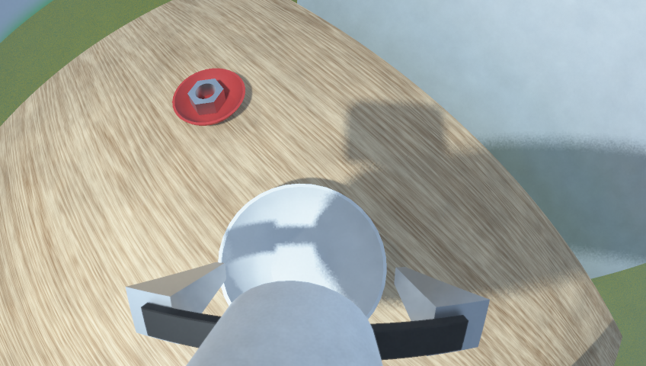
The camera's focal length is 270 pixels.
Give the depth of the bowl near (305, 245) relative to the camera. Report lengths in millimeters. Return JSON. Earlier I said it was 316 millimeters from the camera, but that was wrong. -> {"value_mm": 260}
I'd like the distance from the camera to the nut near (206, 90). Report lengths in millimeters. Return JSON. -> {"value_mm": 304}
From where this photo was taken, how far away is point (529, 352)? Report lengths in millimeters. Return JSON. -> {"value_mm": 241}
